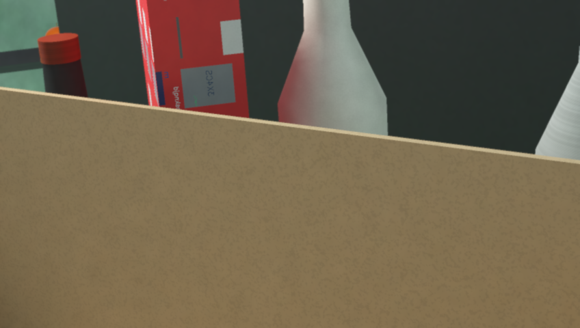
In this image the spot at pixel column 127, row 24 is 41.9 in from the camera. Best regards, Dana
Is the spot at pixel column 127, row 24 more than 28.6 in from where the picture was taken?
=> Yes
